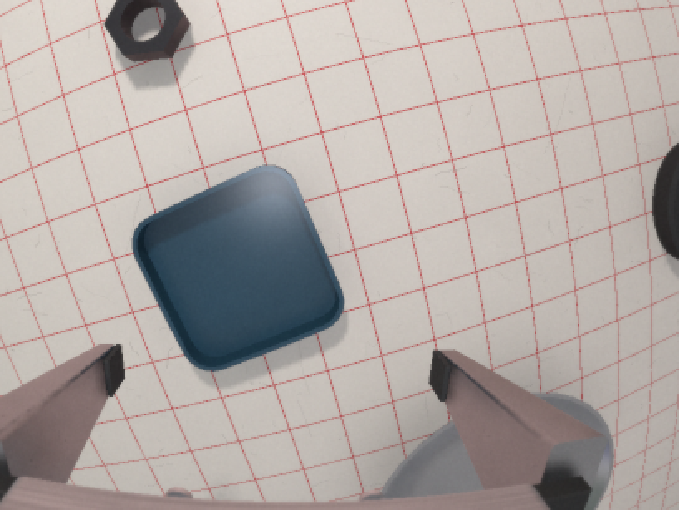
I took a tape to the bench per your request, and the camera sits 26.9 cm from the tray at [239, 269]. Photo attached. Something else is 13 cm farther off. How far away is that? 39.9 cm.
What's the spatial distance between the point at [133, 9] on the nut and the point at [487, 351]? 29.2 cm.
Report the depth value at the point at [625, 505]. 35.4 cm.
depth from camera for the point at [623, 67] 27 cm.
